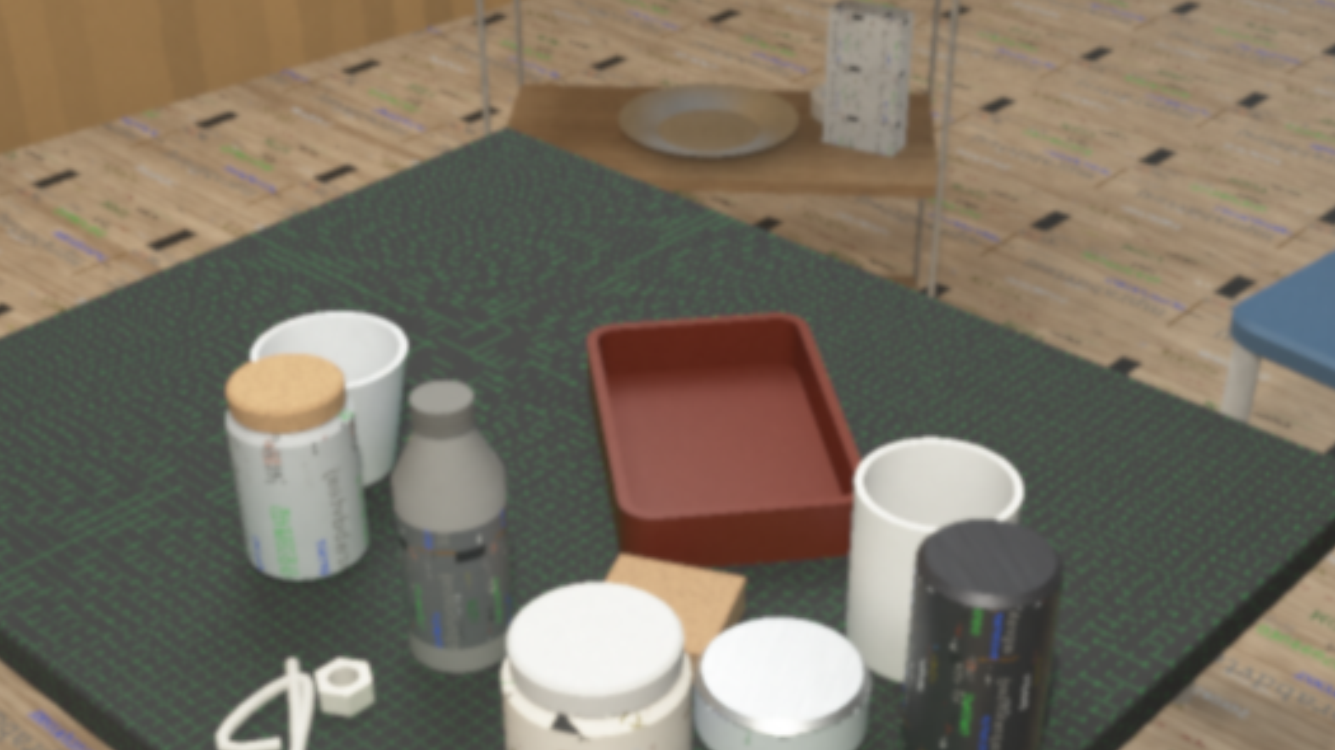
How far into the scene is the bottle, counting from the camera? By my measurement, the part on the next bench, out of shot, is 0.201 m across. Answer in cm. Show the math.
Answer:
Physical size ≈ 5.3 cm
Opposite edges: (398, 530), (507, 522)
Apparent size = √((507 − 398)² + (530 − 522)²) = 109 px
Focal length ≈ 1890 px
Depth = focal length × physical size / apparent size = 1890 × 5.3 / 109 = 91.9 cm
